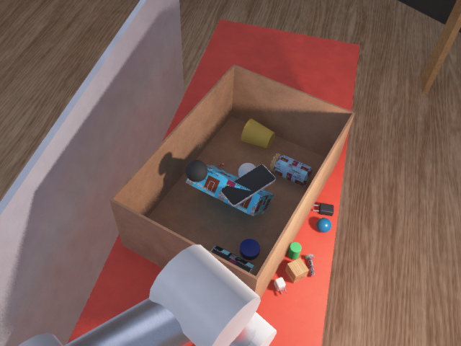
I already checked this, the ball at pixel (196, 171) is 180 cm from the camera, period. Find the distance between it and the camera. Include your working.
Depth: about 180.0 cm (your figure)
So the depth is 180.0 cm.
